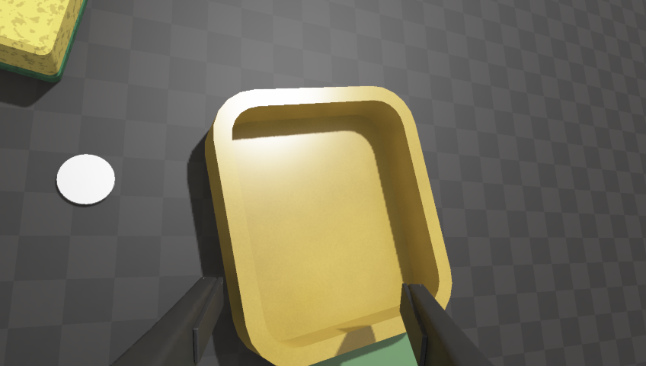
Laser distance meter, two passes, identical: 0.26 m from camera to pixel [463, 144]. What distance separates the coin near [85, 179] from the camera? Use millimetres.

around 170 millimeters

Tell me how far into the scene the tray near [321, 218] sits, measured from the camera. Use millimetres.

around 208 millimeters

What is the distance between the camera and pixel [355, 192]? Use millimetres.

around 218 millimeters

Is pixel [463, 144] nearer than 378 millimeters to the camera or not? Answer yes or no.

yes

